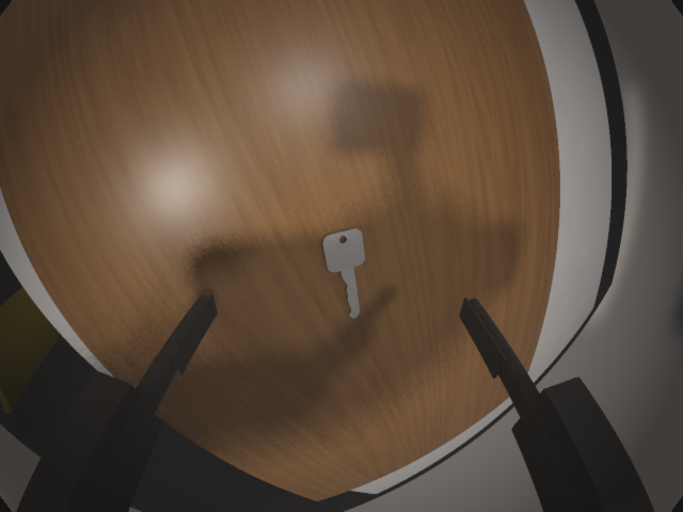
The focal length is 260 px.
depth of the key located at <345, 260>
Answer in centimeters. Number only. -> 13.5
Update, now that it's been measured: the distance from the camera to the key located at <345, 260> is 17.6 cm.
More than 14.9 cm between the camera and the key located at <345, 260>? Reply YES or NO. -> YES
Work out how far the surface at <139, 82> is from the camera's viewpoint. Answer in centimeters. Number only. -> 9.5
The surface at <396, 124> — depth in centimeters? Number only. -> 15.5
